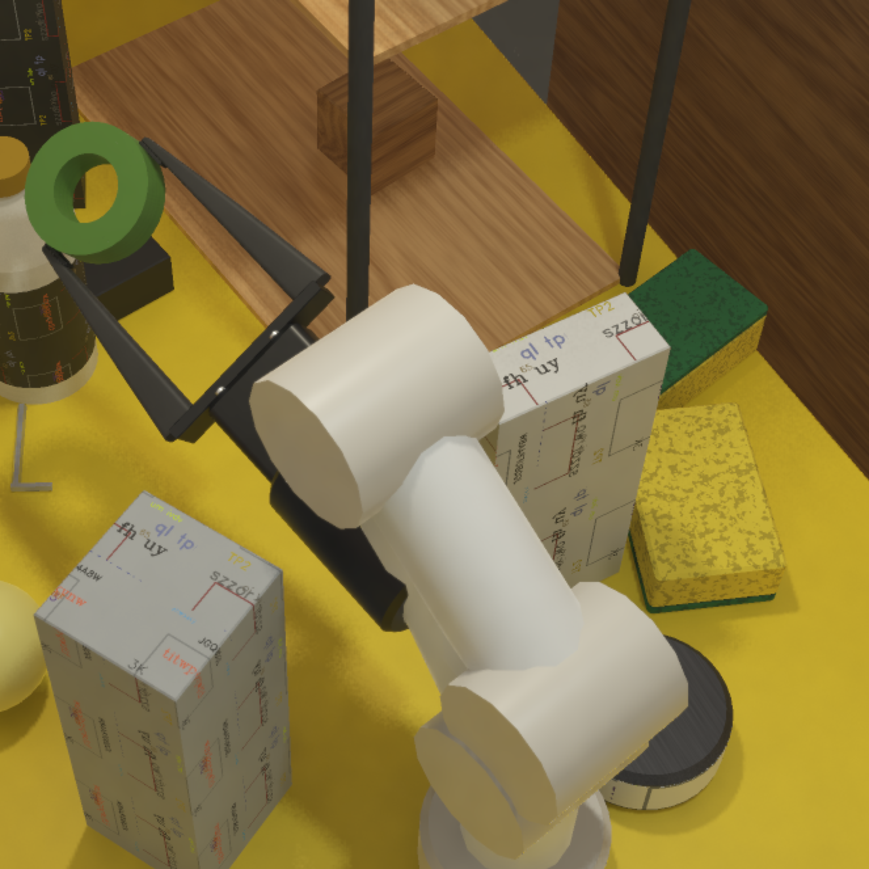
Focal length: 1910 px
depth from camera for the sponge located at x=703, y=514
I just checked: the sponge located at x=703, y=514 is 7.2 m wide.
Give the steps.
7.2 m can't be right, so I'll go by the picture.
Physical size ≈ 7.2 cm
Edges: (632, 514), (767, 499)
Apparent size = √((767 − 632)² + (514 − 499)²) = 136 px
Distance from the camera = focal length × physical size ÷ apparent size = 1910 × 7.2 ÷ 136 = 101.1 cm
